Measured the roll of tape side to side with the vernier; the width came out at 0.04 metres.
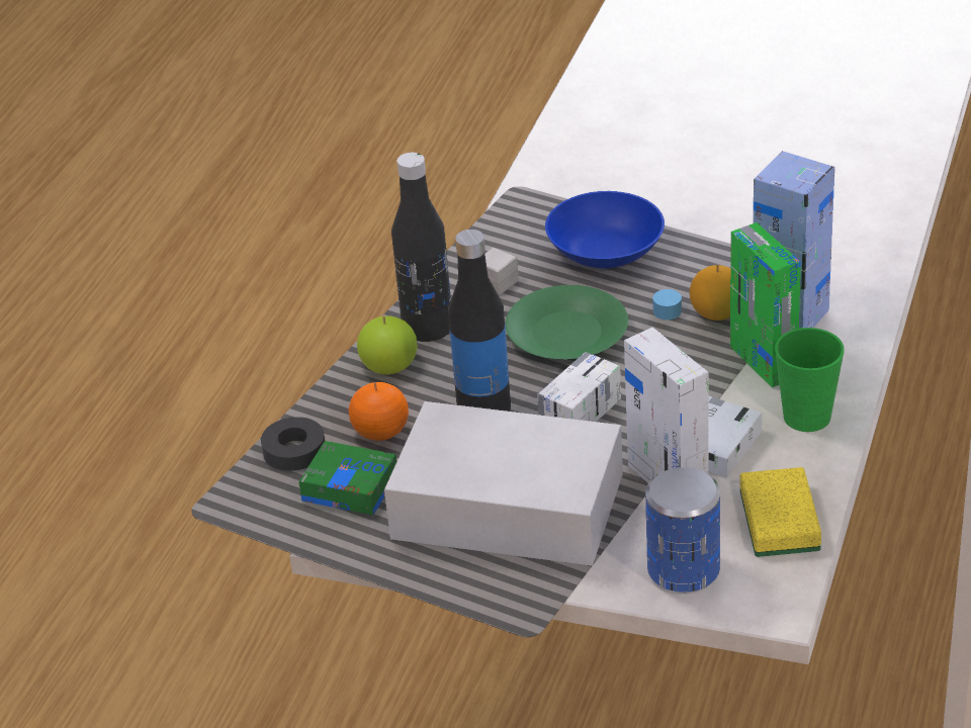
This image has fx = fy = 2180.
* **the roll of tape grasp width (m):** 0.04
